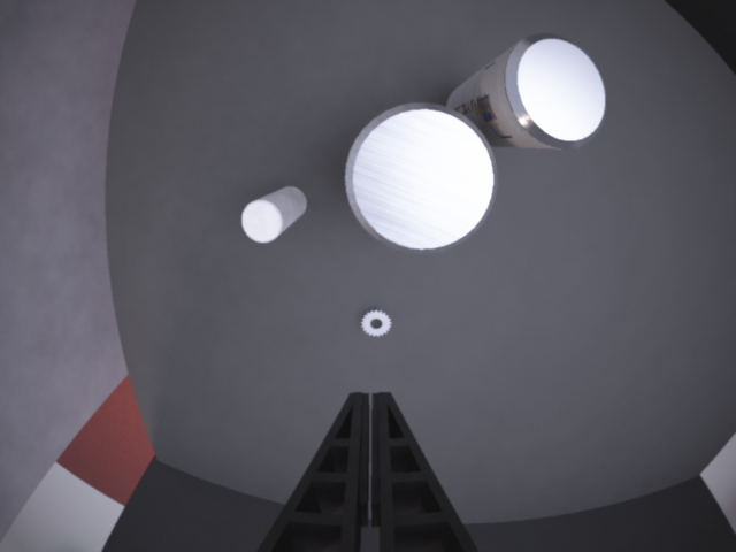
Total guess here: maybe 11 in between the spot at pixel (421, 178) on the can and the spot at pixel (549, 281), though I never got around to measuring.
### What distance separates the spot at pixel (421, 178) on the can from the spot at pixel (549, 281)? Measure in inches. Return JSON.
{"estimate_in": 8.1}

